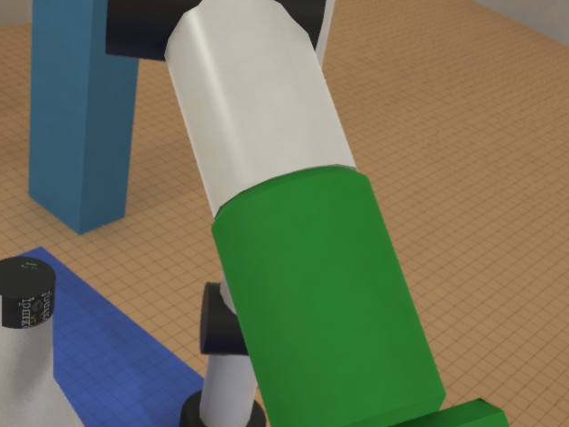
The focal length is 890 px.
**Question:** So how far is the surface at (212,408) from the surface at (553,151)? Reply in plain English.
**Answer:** My estimate is 234 cm.

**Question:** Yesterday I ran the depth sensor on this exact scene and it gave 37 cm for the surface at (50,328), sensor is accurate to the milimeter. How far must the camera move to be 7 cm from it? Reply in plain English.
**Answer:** It works out to 30 cm.

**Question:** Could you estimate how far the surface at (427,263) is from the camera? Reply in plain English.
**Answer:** The camera is 197.7 cm from the surface at (427,263).

